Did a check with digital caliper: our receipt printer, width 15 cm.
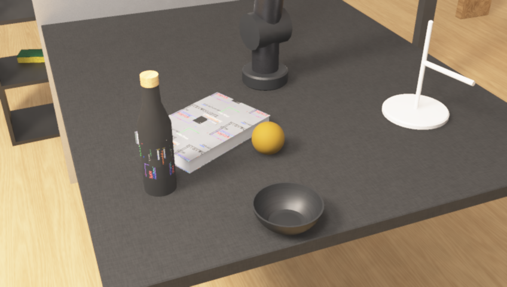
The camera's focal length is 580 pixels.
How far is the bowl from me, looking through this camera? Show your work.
True size ≈ 11.9 cm
Edges: (253, 208), (323, 208)
Apparent size = 323 - 253 = 70 px
Distance = focal length × true size / apparent size = 580 × 11.9 / 70 = 98.6 cm
